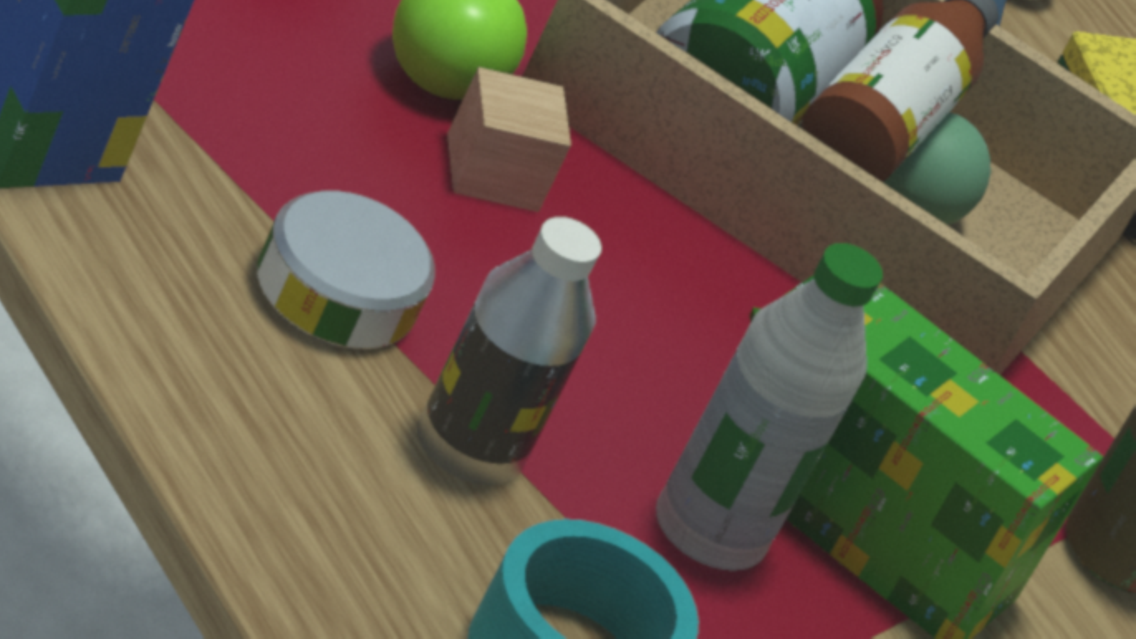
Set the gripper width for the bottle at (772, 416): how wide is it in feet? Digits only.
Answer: 0.2
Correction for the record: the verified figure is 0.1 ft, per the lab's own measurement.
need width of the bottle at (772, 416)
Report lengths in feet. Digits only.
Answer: 0.1
